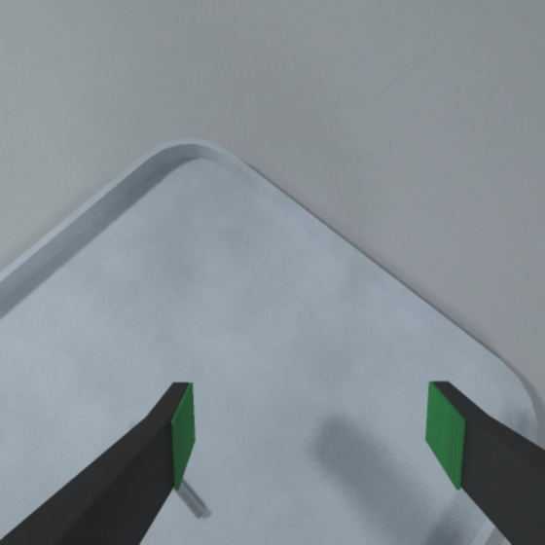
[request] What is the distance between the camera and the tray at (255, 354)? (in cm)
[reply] 18.6 centimetres
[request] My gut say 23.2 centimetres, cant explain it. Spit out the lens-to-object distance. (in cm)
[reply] 18.6 centimetres
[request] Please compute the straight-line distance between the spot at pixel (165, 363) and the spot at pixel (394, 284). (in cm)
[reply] 11 centimetres
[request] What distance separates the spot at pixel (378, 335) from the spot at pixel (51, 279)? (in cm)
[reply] 15.8 centimetres
